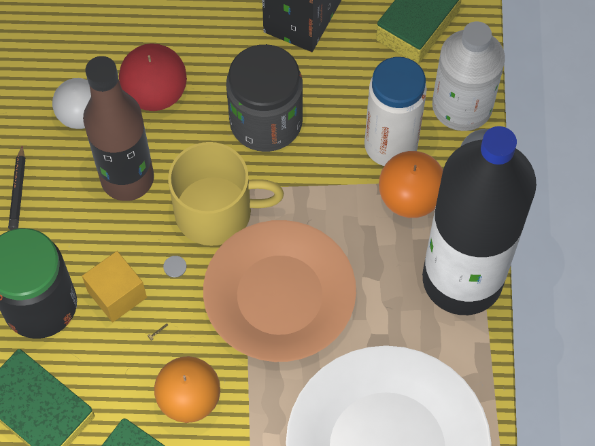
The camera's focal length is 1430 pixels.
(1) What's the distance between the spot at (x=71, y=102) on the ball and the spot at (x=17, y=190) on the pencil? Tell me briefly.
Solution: ~0.11 m
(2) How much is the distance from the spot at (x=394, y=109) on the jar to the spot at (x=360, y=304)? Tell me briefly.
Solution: Approximately 0.21 m.
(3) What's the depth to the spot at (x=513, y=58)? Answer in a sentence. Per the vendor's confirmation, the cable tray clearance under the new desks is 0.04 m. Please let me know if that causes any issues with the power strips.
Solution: The camera is 2.43 m from the spot at (x=513, y=58).
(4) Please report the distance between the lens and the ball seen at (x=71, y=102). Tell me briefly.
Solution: About 1.57 m from the camera.
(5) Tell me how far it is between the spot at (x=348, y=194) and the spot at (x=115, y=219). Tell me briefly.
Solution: roughly 0.26 m
